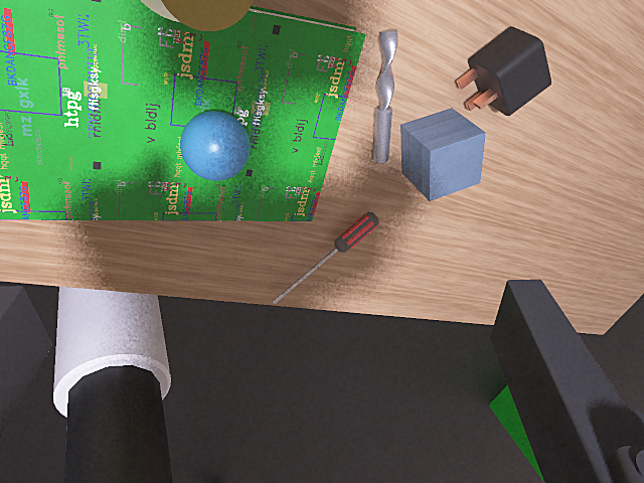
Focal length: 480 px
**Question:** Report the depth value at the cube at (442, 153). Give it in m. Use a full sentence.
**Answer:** Seen from the camera, the cube at (442, 153) lies at a depth of 0.336 meters.

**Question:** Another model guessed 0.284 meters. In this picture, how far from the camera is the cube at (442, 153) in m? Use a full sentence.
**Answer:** The camera is separated from the cube at (442, 153) by 0.336 meters.

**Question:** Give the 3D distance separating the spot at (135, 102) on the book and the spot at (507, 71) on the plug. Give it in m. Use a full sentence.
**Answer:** The straight-line distance between the spot at (135, 102) on the book and the spot at (507, 71) on the plug is 0.238 meters.

